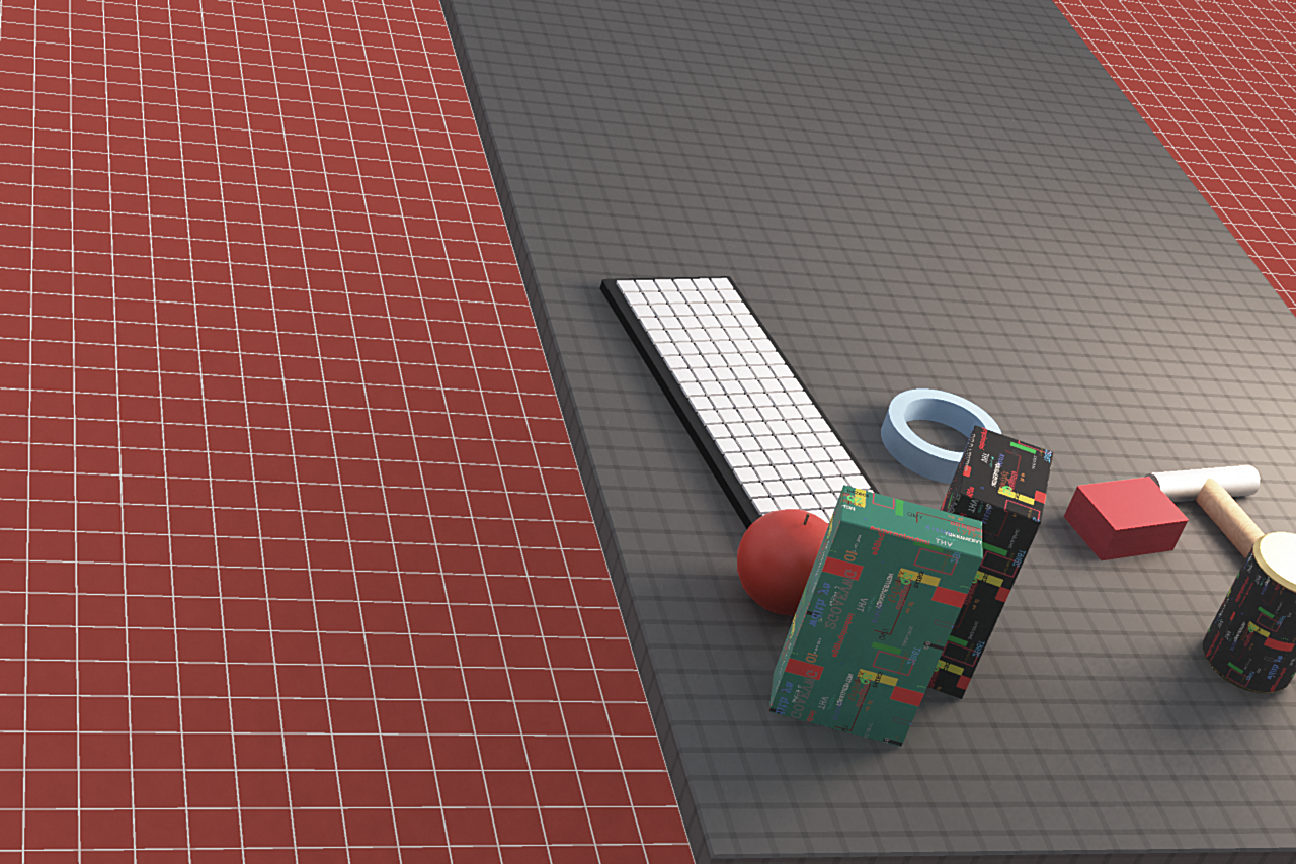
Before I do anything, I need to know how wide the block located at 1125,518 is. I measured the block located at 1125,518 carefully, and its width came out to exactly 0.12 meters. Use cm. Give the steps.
Actual size: about 12.0 cm (given)
There's nothing to calculate: the width is 12.0 cm.
